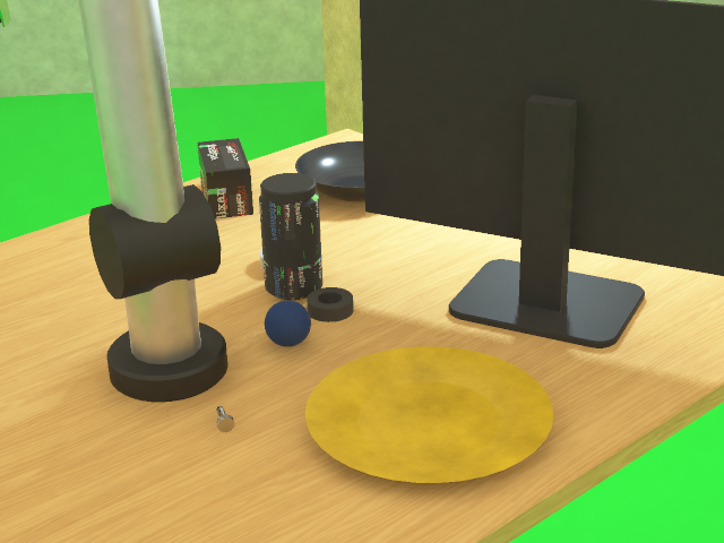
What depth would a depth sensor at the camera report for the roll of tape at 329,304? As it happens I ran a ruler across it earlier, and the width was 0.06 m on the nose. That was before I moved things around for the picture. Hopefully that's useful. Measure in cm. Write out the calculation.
Actual size = 6.0 cm, as given
Edge pixels: (307, 304), (352, 304)
Size in pixels = 352 - 307 = 45 px
Focal length ~ 1230 px
Distance from the camera = focal length * actual size / size in pixels = 1230 * 6.0 / 45 = 164.0 cm
